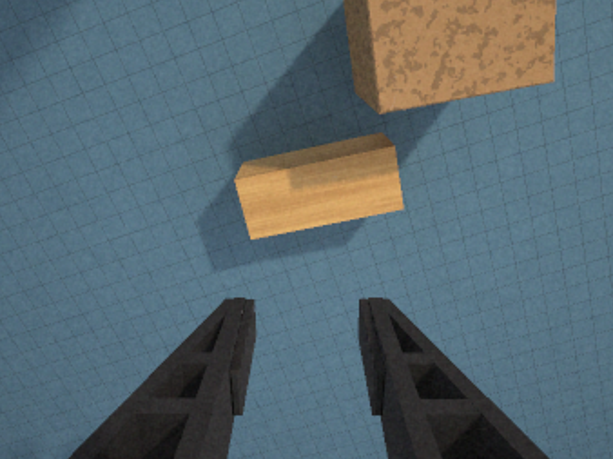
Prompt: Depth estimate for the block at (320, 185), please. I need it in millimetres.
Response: 266 mm.

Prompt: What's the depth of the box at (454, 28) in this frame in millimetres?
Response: 188 mm.

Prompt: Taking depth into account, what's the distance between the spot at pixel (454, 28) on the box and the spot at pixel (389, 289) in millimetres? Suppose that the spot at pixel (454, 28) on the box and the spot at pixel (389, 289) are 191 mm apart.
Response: 191 mm.

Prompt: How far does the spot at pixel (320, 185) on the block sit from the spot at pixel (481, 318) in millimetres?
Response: 169 mm.

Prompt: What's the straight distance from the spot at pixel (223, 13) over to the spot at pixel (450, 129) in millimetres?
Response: 150 mm.

